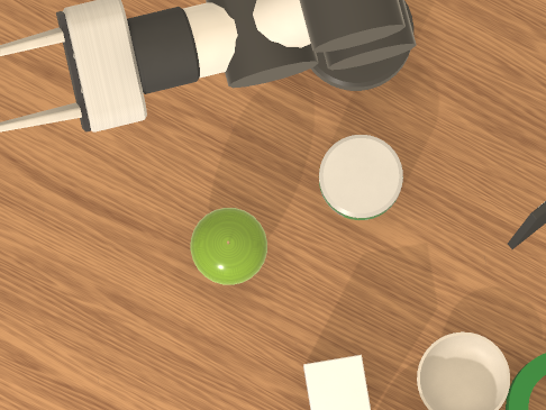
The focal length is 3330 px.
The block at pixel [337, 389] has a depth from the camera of 3.3 m.
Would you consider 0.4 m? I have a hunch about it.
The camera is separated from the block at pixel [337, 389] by 3.3 m.
